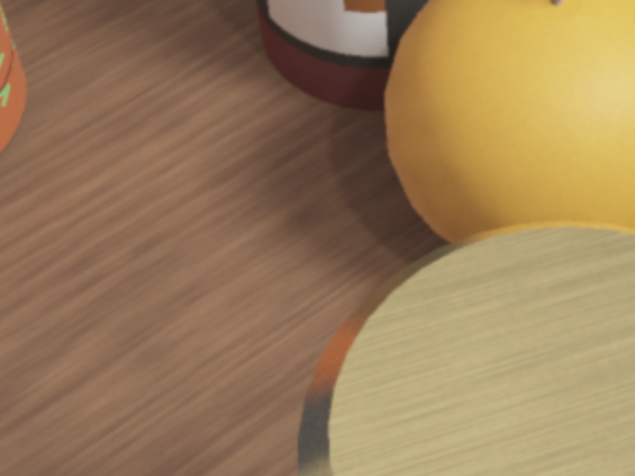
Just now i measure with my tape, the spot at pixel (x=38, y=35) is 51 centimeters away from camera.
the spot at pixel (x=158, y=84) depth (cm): 49
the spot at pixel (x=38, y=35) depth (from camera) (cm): 51
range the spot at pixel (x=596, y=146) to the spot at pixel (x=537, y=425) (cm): 16
